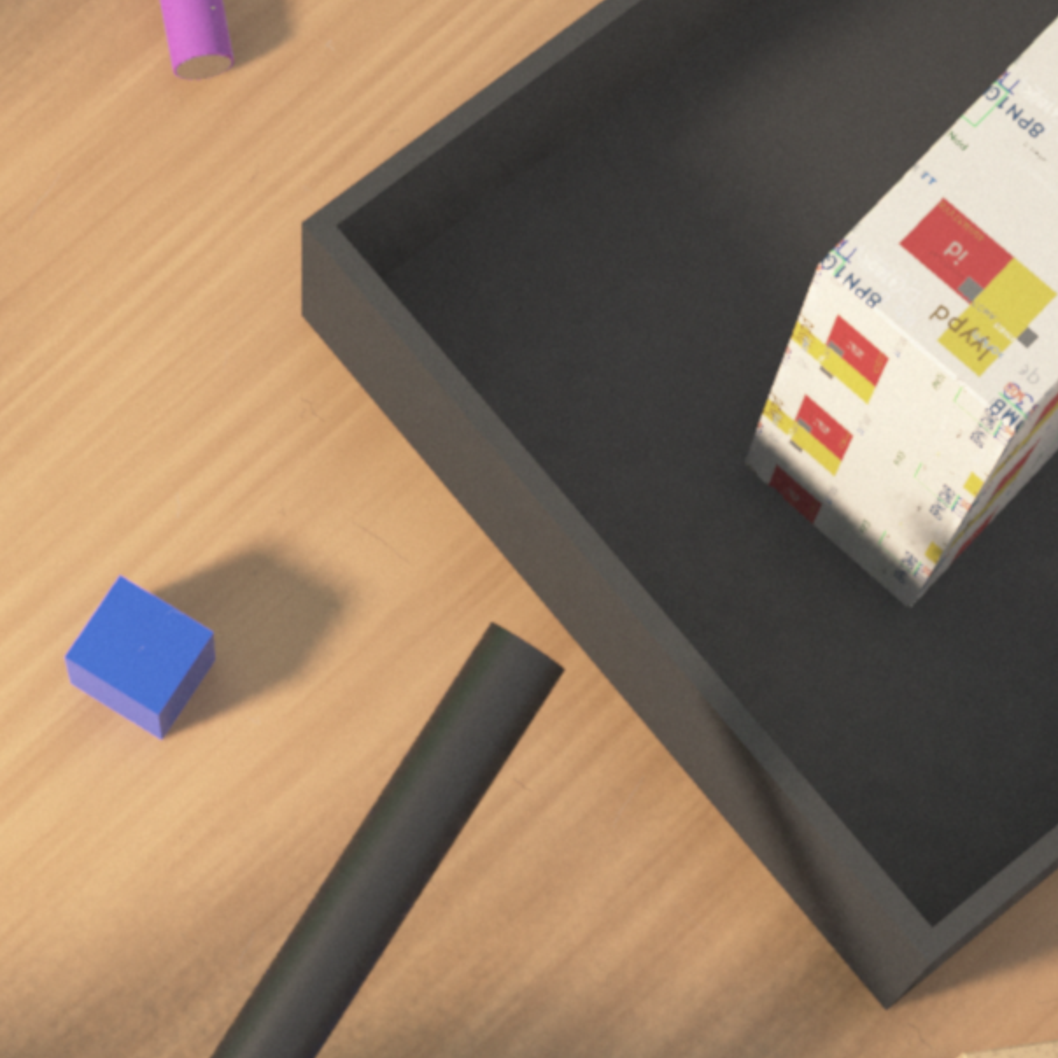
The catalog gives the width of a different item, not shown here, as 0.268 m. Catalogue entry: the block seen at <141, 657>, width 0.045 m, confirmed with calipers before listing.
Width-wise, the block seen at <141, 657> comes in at 0.045 m.
